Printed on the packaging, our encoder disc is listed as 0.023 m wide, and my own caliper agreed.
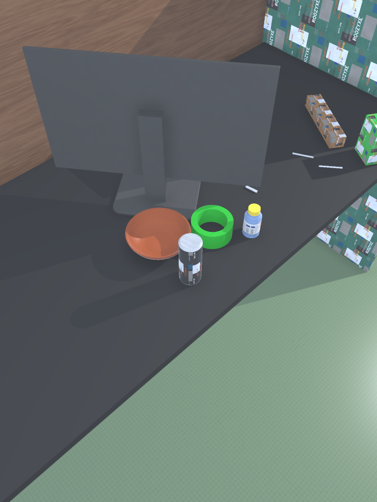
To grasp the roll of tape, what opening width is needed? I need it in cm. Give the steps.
Depth ≈ 118.6 cm
Opposite edges: (191, 226), (232, 226)
Span in pixels = 232 − 191 = 41 px
Focal length ≈ 480 px
True span = depth × span in pixels ÷ focal length = 118.6 × 41 ÷ 480 = 10.1 cm
